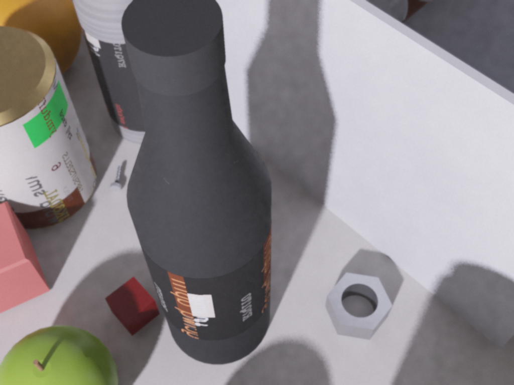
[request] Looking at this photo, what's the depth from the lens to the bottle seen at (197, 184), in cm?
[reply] 23.8 centimetres.
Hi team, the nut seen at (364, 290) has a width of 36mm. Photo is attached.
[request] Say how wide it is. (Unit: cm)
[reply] 3.6 centimetres.
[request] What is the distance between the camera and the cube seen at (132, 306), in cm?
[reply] 37.5 centimetres.
